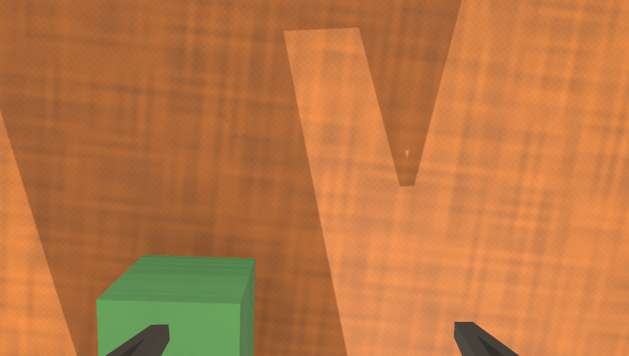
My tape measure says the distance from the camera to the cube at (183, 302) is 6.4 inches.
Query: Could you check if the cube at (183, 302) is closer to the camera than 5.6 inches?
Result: no
